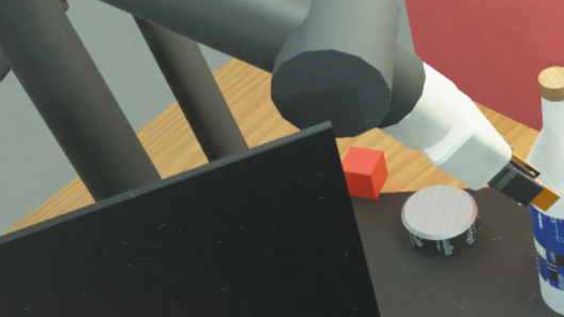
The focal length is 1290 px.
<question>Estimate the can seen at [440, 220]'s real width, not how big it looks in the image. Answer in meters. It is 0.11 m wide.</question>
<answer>0.11 m</answer>
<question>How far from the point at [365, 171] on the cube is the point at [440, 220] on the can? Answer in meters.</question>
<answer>0.15 m</answer>
